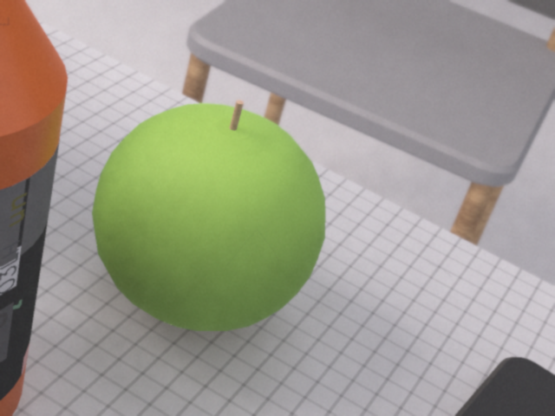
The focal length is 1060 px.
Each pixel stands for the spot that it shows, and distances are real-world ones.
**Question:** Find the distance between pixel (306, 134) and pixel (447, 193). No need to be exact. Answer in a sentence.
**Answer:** It comes to 30 centimetres.

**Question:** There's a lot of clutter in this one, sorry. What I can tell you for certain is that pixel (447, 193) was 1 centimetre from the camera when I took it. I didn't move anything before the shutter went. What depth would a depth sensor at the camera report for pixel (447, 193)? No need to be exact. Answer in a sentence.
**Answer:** About 203 centimetres, going by the photo. Is 1 centimetre a typo?

